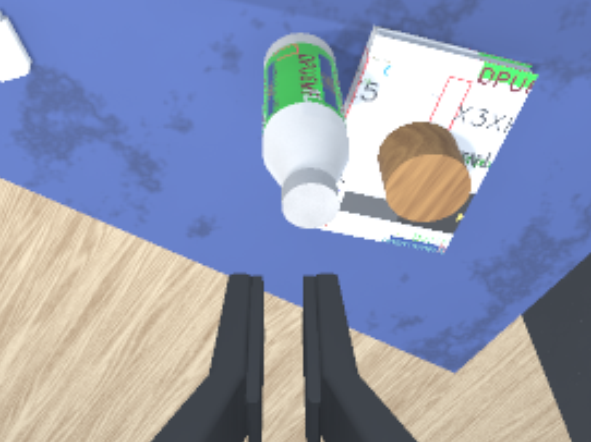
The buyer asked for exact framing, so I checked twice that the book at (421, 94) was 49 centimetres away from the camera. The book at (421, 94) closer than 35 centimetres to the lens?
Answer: No
